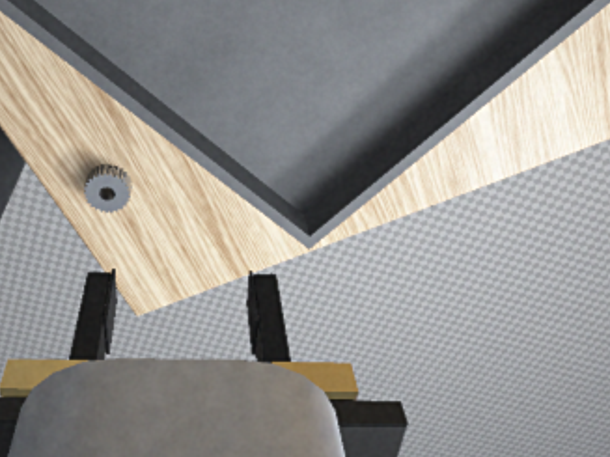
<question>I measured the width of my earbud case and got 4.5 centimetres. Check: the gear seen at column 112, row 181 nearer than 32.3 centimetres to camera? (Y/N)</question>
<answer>N</answer>
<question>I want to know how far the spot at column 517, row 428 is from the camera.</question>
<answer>I'd say 199.1 centimetres.</answer>
